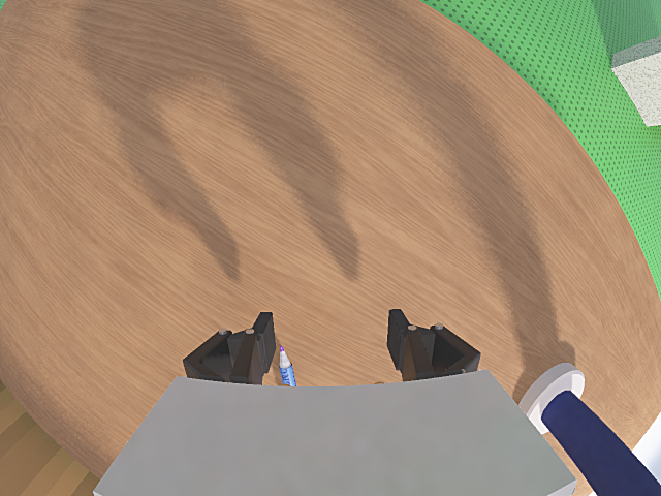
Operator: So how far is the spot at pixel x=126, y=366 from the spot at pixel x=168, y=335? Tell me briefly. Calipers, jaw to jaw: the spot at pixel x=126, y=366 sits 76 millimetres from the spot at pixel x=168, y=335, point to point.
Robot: Straight line: 76 millimetres.
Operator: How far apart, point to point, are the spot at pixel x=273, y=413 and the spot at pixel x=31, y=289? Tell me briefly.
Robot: I get 345 millimetres.
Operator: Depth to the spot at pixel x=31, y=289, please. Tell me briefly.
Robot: The camera is 188 millimetres from the spot at pixel x=31, y=289.
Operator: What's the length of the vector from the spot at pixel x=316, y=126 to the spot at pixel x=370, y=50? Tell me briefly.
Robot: It comes to 68 millimetres.
